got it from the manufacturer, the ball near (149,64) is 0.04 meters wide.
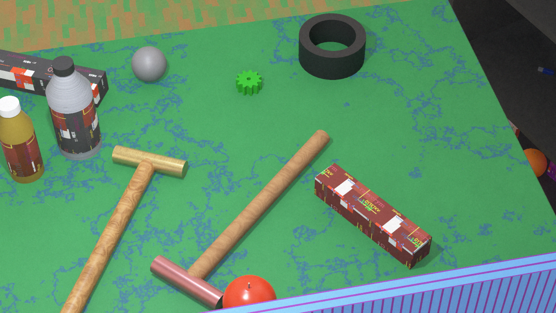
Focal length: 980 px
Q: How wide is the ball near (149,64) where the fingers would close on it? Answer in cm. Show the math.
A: Actual size = 4.0 cm (given)
There's nothing to calculate: the width is 4.0 cm.
